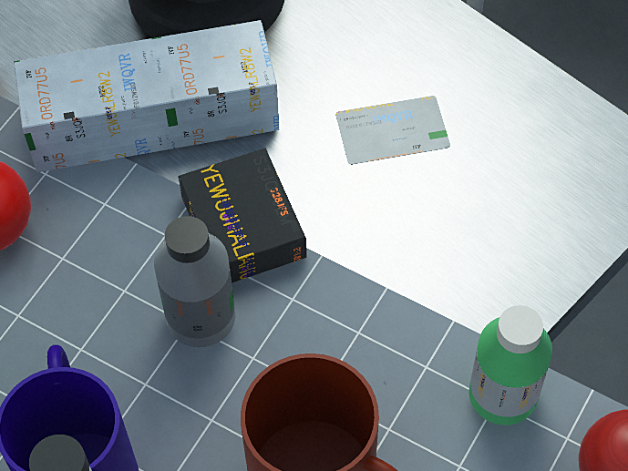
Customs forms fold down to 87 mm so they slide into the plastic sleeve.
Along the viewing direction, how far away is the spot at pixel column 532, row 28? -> It's roughly 2397 mm from the lens.
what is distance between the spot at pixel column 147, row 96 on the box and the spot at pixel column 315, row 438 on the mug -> Approximately 300 mm.
